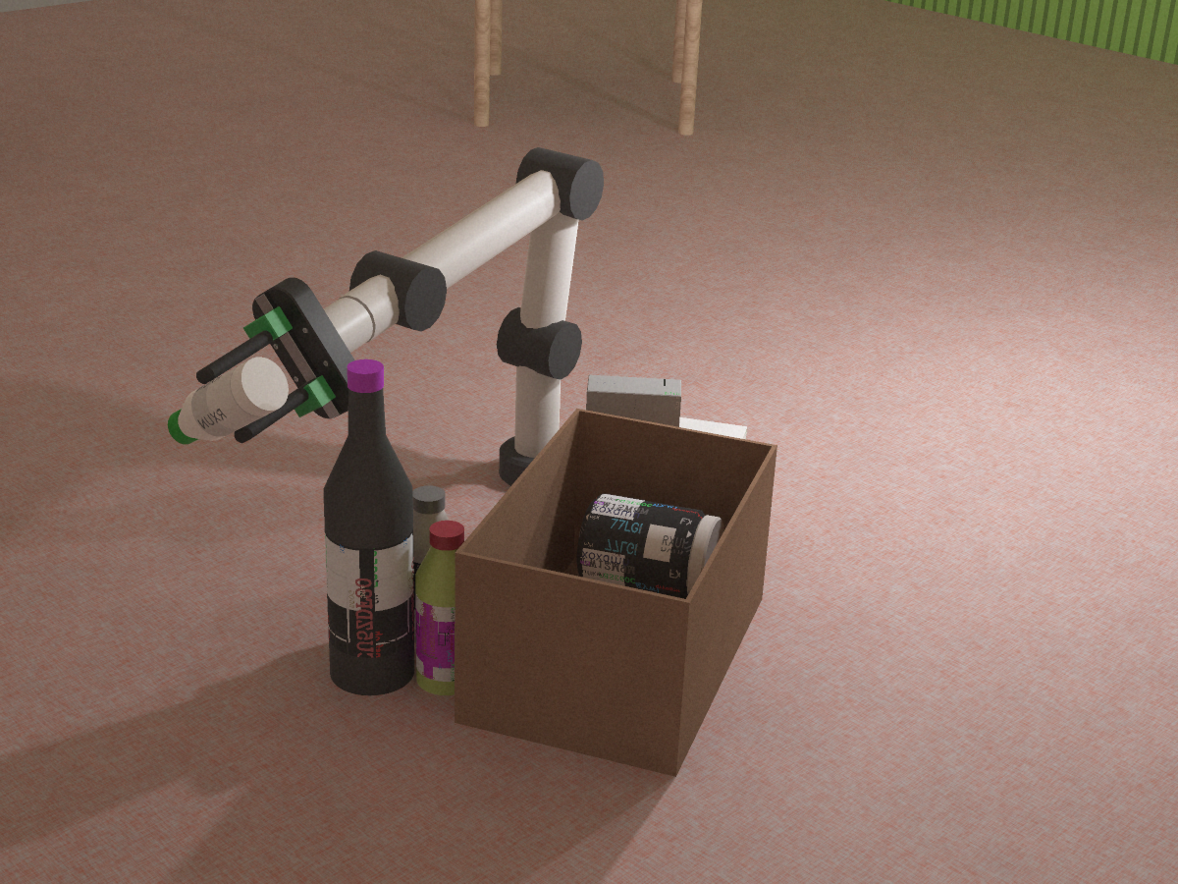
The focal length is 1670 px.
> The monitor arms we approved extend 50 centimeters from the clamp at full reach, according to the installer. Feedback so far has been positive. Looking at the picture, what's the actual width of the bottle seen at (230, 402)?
4 centimeters or so.
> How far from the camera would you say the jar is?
Around 153 centimeters.
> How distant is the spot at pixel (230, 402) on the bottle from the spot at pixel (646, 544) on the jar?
It's about 41 centimeters.
